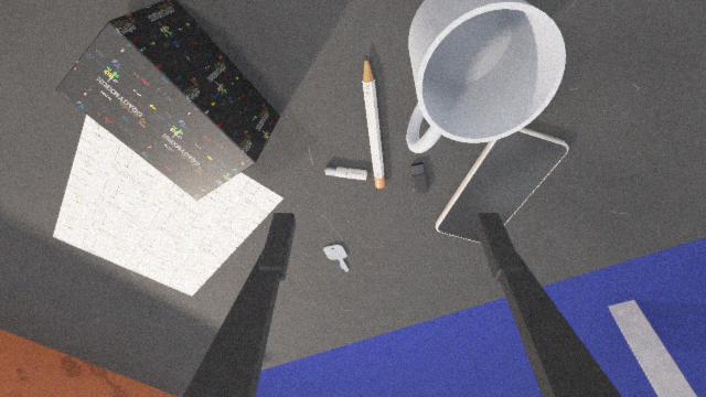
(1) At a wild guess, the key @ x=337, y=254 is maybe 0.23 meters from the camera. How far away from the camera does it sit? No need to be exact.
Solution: 0.44 meters
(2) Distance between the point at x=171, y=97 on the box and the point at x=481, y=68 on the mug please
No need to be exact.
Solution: 0.24 meters
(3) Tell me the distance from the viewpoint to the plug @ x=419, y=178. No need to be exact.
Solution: 0.34 meters
